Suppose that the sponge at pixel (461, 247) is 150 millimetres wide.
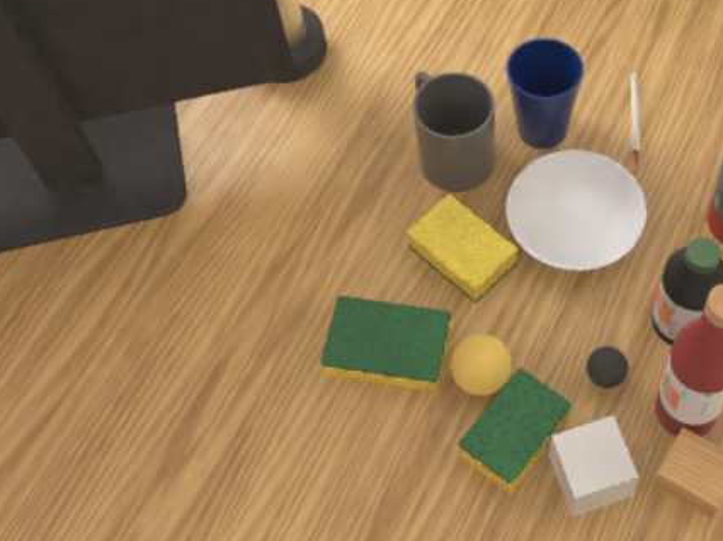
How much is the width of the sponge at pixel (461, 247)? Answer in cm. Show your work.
True size = 15.0 cm (given)
So the width is 15.0 cm.
